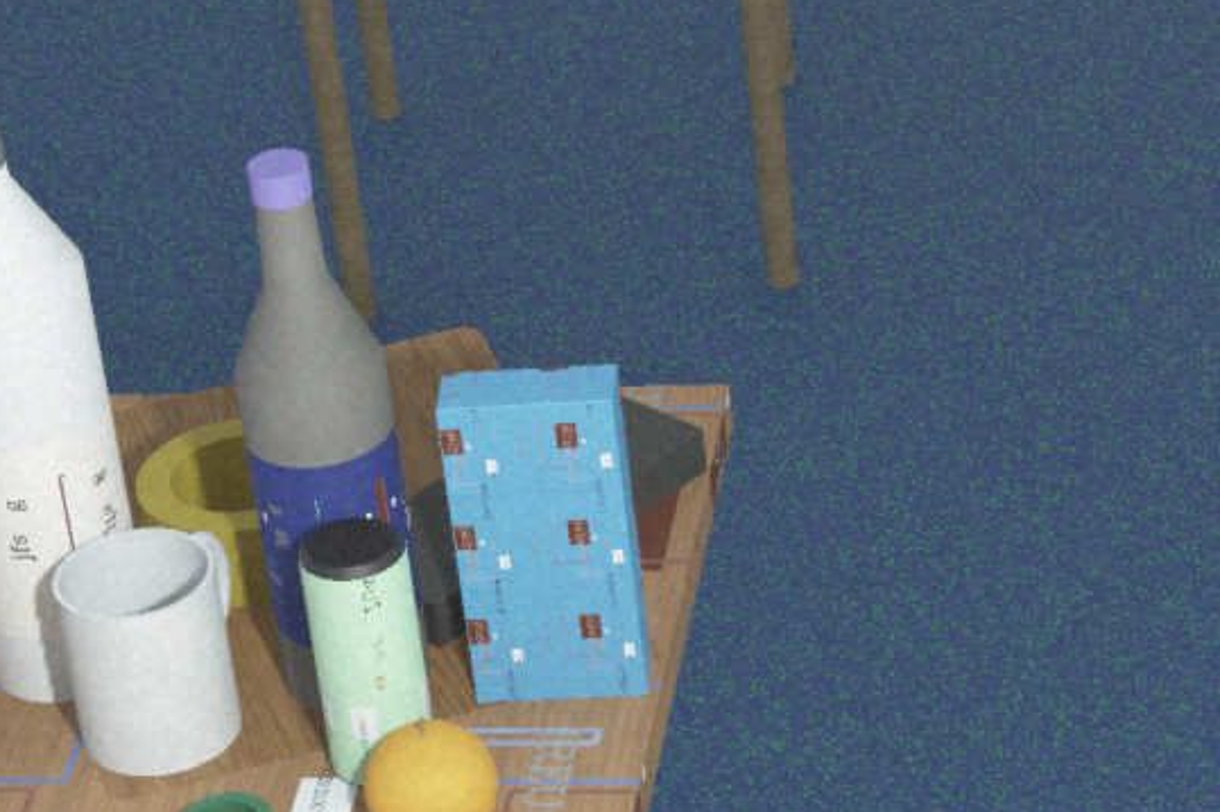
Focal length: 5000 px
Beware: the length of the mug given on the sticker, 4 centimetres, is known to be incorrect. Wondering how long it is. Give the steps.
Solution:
Depth ≈ 253.9 cm
Edges: (131, 529), (179, 769)
Size in pixels = √((179 - 131)² + (769 - 529)²) = 245 px
Real size = depth · size in pixels / focal length = 253.9 · 245 / 5000 = 12.4 cm
